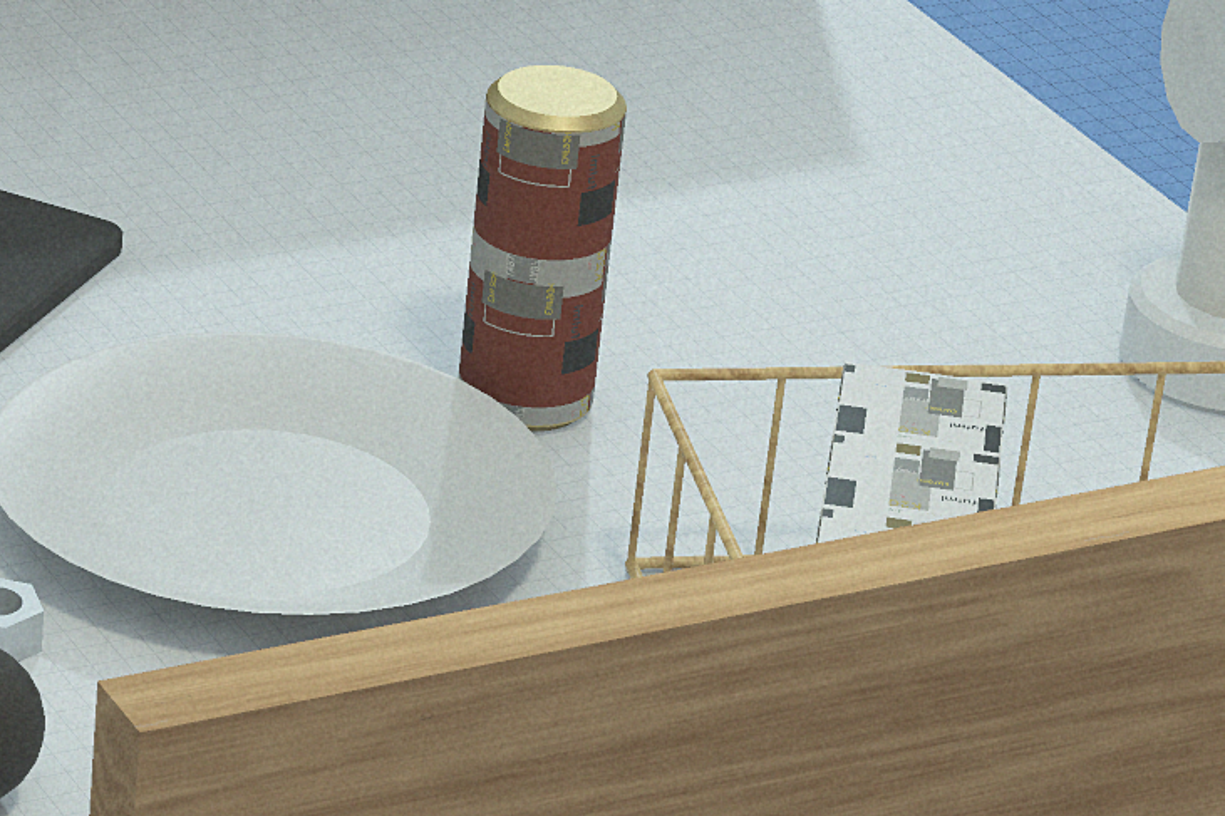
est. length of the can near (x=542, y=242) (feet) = 0.4
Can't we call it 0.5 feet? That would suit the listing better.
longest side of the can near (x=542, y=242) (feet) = 0.4
